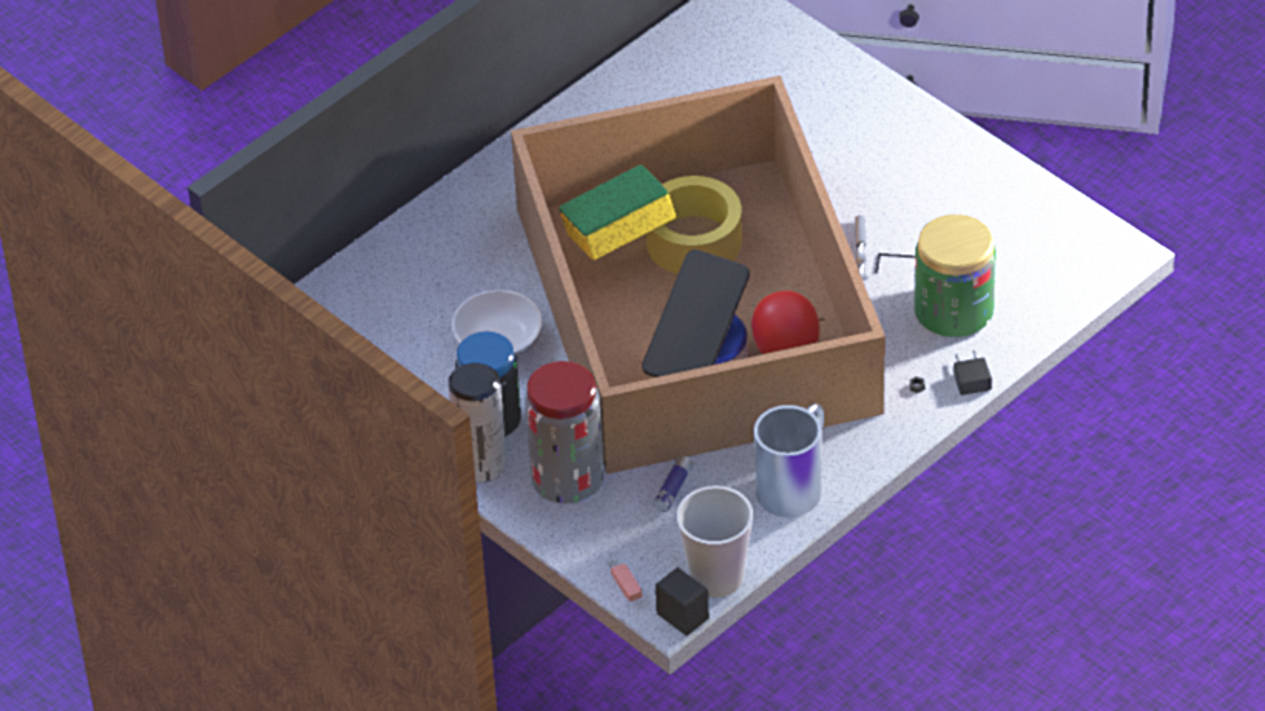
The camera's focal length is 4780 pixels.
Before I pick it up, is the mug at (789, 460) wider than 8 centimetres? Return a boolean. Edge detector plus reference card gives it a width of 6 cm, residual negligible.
false
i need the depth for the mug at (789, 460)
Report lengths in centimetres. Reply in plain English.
Depth: 441 centimetres.
